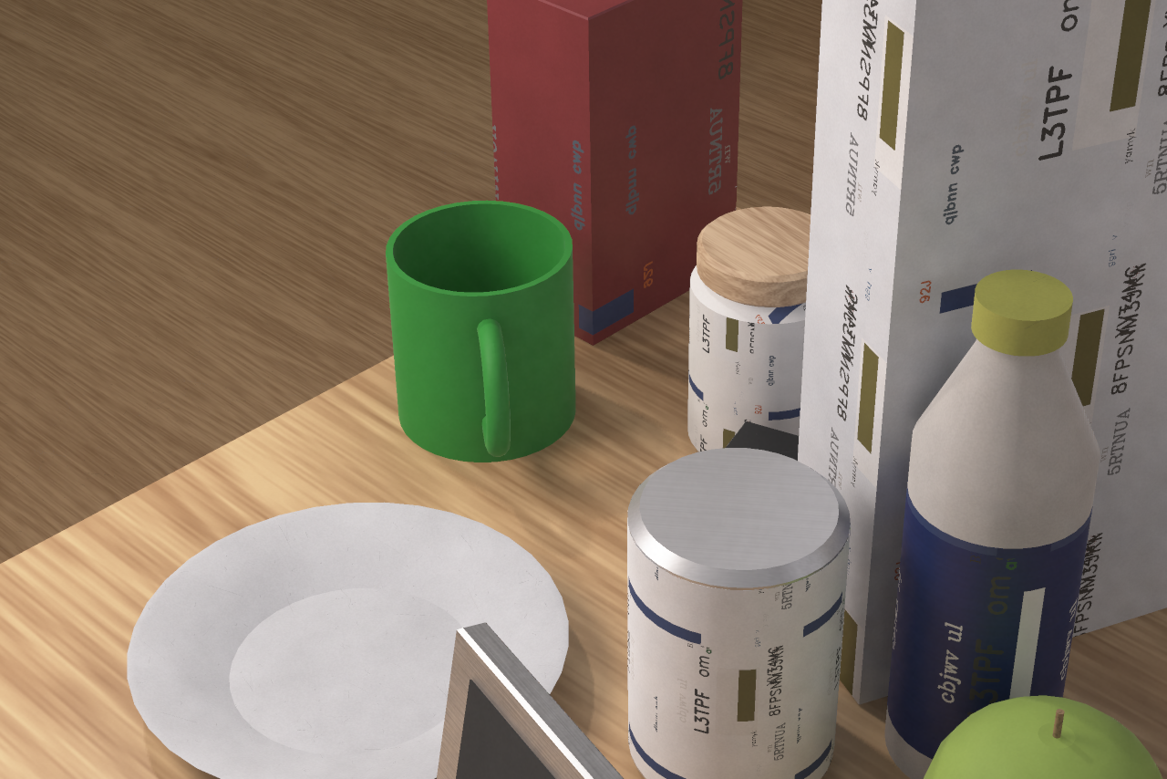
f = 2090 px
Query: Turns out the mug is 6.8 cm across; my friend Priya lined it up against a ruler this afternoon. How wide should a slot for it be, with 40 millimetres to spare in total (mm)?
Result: That comes to 108 millimetres.
